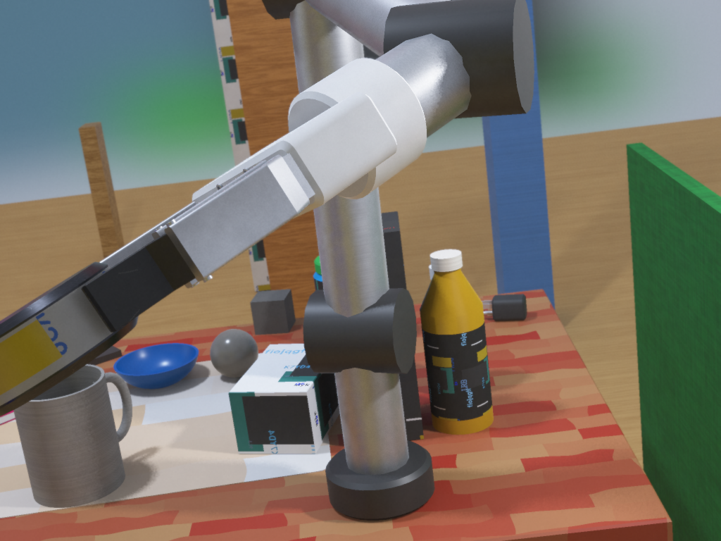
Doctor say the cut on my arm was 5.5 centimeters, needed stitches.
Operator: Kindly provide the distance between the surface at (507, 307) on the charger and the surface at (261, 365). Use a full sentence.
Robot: The straight-line distance between the surface at (507, 307) on the charger and the surface at (261, 365) is 36.4 centimeters.
